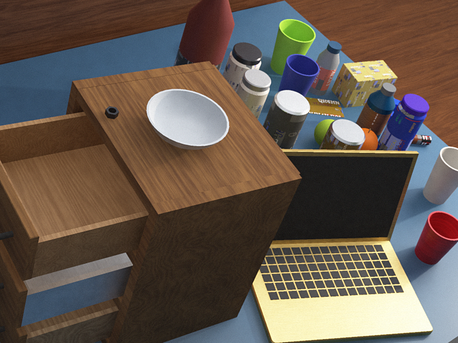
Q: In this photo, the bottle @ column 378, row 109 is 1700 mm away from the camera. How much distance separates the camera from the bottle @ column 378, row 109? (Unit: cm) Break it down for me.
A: Depth ≈ 170.0 cm (given)
No estimate is needed, so the answer is 170.0 cm.
